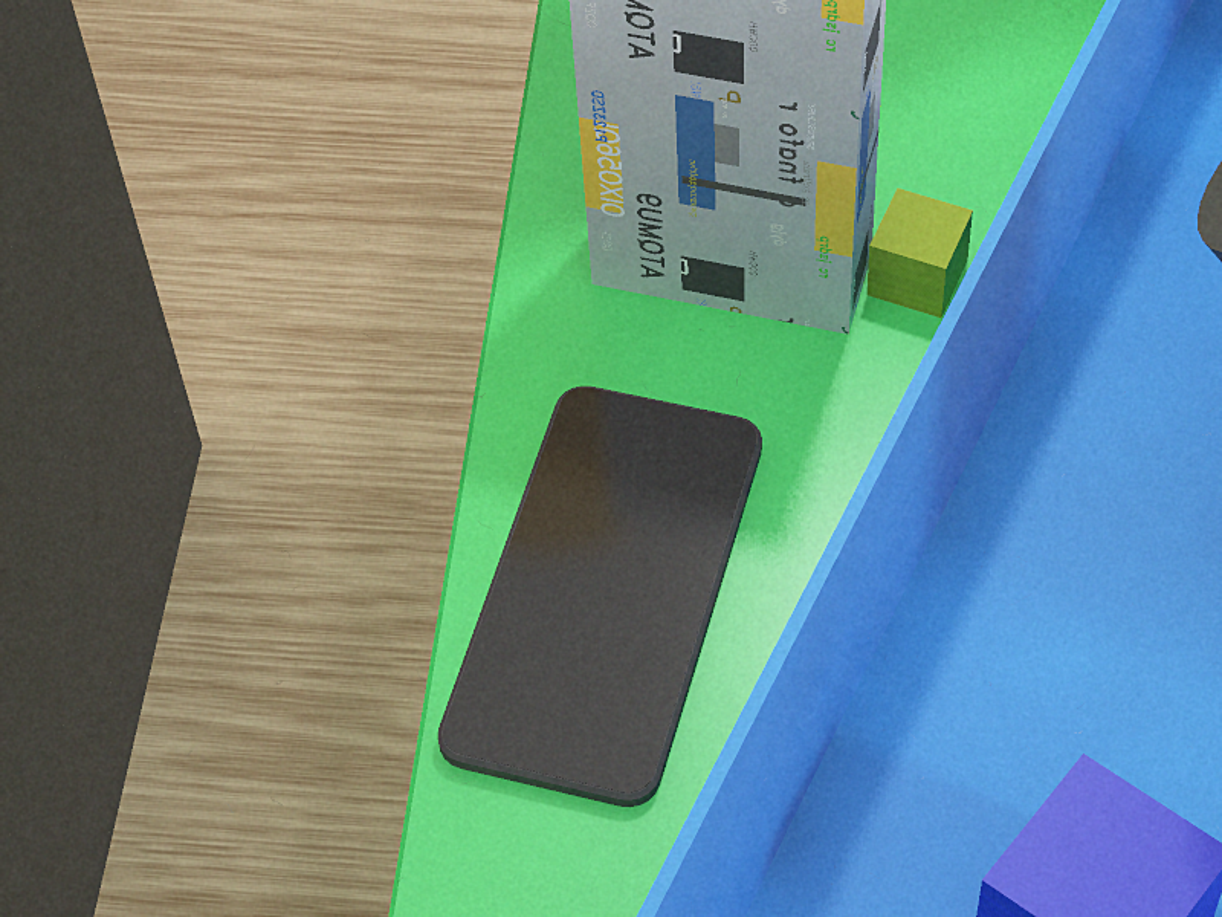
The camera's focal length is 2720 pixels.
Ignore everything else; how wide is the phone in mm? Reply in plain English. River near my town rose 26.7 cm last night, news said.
Maybe 77 mm.
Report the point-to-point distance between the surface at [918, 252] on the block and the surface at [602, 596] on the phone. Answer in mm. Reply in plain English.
Estimated: 175 mm.
